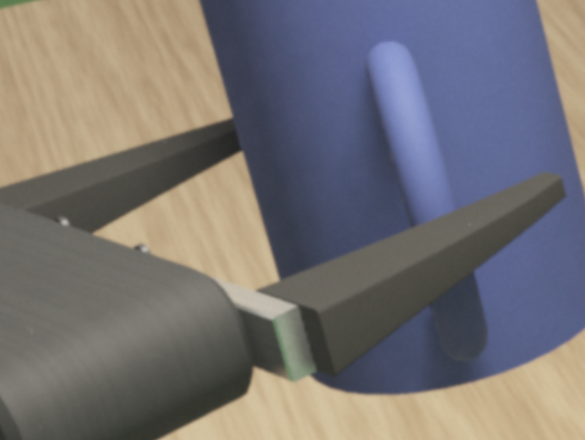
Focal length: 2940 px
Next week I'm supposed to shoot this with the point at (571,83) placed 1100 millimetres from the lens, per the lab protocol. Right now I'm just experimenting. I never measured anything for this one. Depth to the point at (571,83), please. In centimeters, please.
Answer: It's roughly 149.9 cm from the lens.
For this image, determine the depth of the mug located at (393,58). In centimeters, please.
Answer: Close to 58.6 cm.
